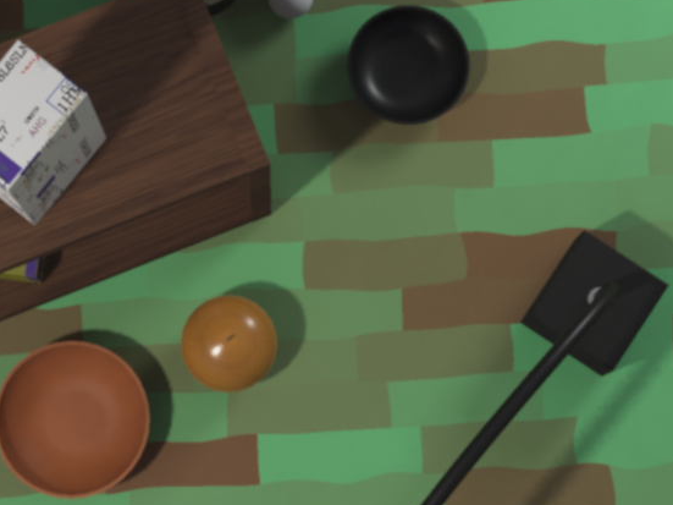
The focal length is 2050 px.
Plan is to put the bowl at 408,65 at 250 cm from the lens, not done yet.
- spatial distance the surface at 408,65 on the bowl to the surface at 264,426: 34 cm
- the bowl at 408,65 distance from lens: 182 cm
